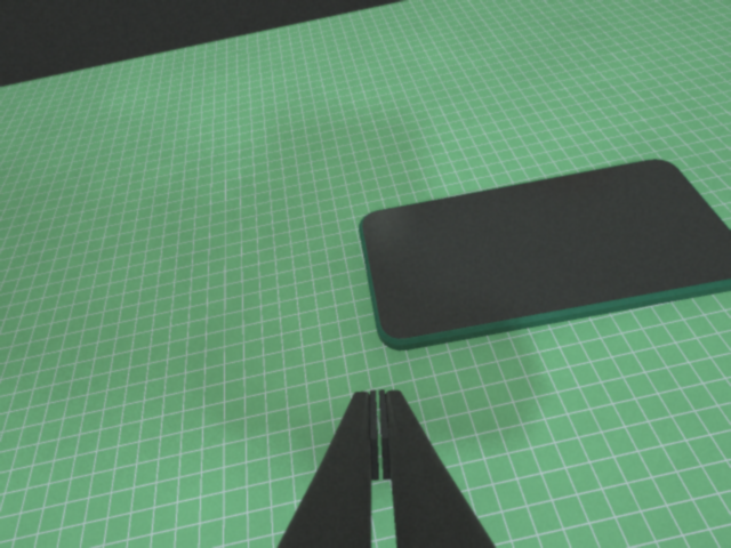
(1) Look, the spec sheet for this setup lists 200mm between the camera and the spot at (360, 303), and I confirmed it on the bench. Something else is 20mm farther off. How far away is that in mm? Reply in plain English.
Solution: That comes to 220mm.
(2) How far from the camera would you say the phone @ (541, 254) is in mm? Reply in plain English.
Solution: The phone @ (541, 254) sits 194mm from the camera.
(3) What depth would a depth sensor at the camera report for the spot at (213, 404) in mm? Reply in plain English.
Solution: The camera sees the spot at (213, 404) at a depth of 180mm.
